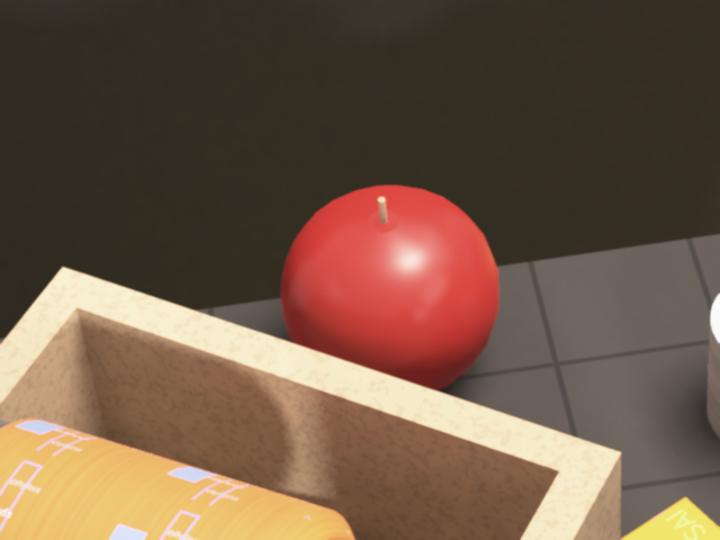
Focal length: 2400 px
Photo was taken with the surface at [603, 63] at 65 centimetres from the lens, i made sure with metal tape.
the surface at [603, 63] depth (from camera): 65 centimetres
